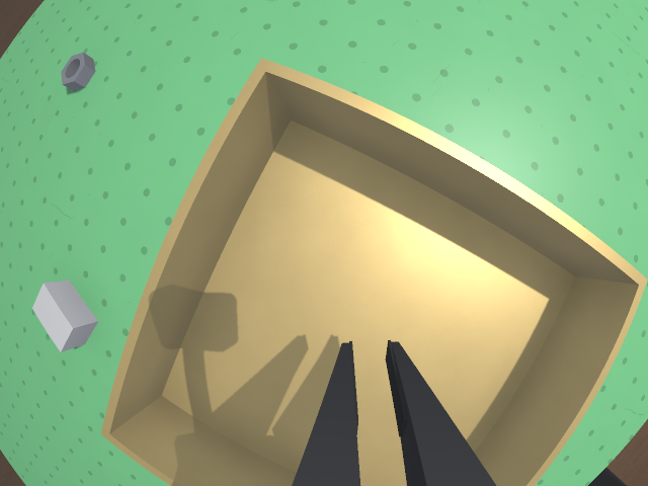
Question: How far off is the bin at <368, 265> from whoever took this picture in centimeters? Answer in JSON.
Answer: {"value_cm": 21.2}

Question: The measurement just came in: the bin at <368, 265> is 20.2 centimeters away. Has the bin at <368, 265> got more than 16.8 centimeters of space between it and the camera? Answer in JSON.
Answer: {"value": true}

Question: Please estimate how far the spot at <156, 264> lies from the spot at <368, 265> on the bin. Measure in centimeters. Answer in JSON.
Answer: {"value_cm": 12.1}

